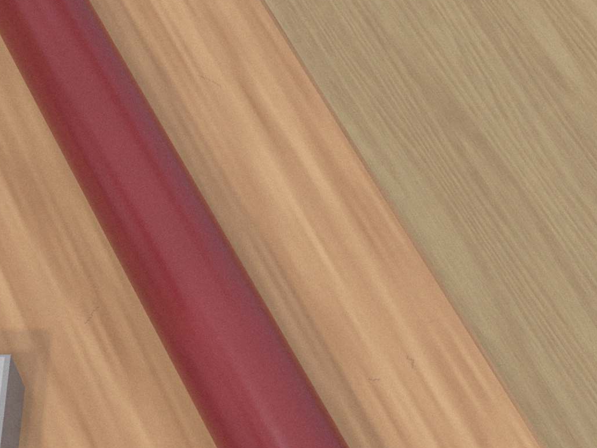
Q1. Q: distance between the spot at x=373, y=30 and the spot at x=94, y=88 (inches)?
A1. 44 inches

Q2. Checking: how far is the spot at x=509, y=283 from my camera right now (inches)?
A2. 48.3 inches

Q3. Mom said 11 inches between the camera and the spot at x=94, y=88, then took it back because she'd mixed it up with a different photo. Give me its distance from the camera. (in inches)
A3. 11.6 inches

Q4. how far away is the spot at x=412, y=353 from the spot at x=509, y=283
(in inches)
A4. 37.6 inches

